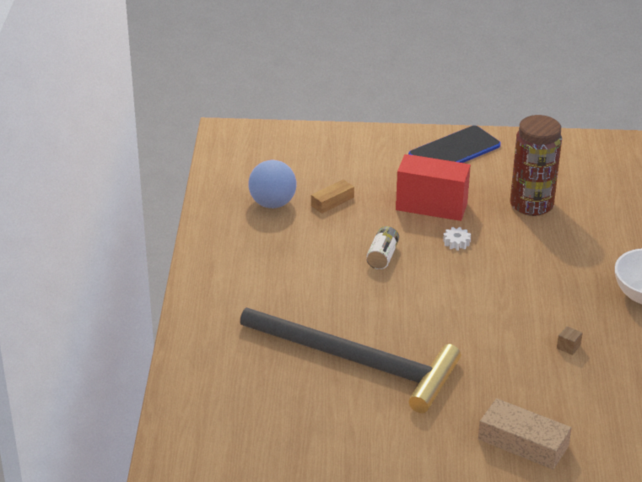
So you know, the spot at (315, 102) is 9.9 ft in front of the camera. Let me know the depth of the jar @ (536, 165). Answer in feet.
5.4 ft
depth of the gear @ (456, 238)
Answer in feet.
5.4 ft
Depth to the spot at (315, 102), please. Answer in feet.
9.9 ft
